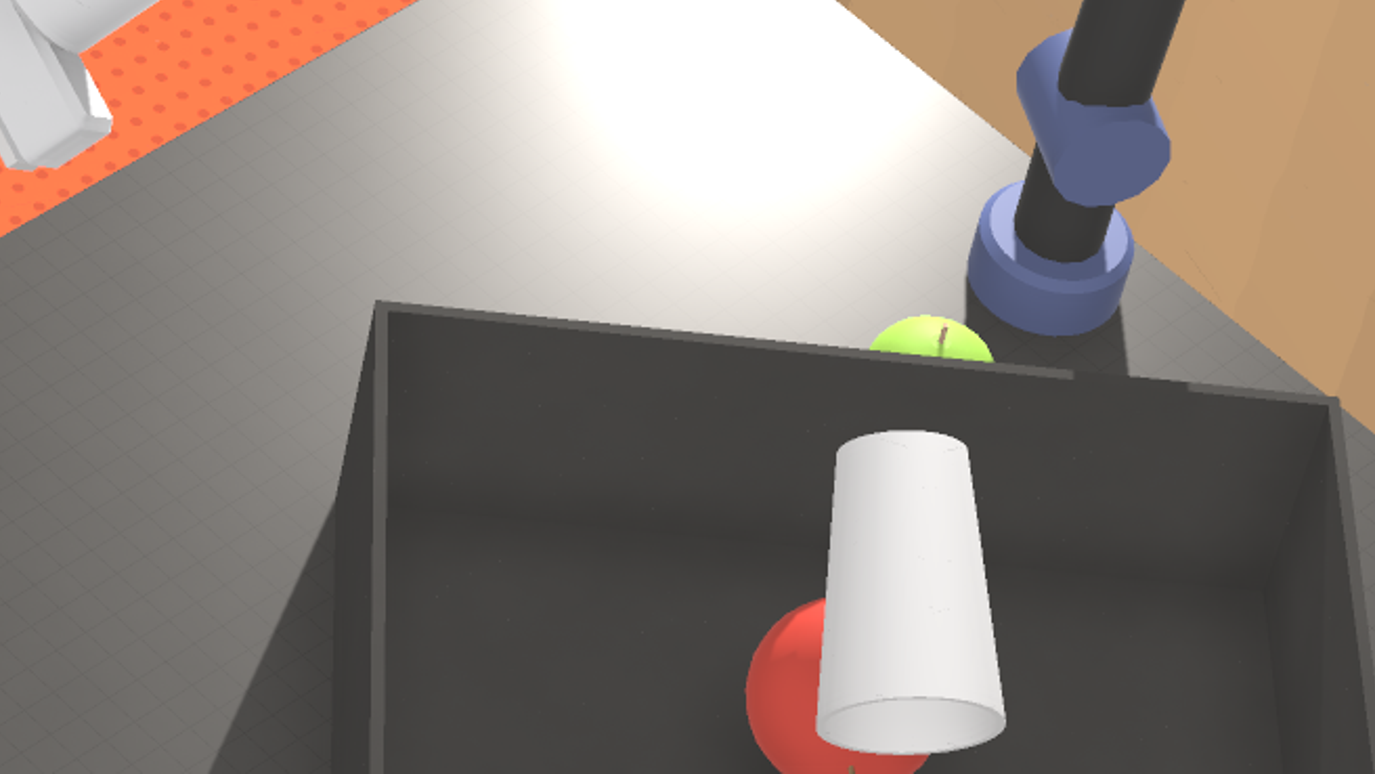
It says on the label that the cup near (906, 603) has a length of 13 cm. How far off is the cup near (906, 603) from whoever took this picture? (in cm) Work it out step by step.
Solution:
Physical size = 13.0 cm (from the question)
Edges: (910, 431), (910, 754)
Size in the image = 754 - 431 = 323 px
Focal length ≈ 6740 px
Depth = focal length * physical size / size in the image = 6740 * 13.0 / 323 = 271.3 cm
